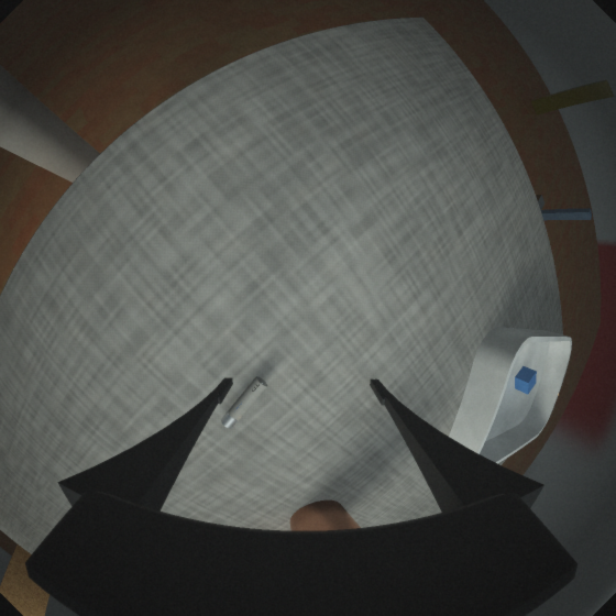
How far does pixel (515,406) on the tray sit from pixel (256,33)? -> Roughly 156.4cm
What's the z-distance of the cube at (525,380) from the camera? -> Roughly 27cm
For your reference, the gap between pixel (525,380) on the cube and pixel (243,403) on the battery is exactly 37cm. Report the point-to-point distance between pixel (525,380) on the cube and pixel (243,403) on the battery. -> 37cm
